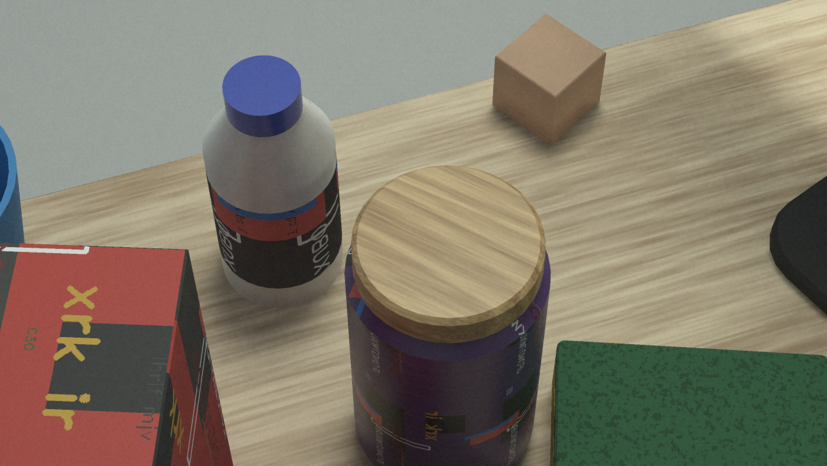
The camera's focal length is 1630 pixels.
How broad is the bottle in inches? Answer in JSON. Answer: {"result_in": 2}
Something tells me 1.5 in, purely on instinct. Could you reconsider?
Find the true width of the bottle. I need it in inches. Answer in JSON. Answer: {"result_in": 2}
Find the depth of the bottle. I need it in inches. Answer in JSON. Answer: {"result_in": 24.9}
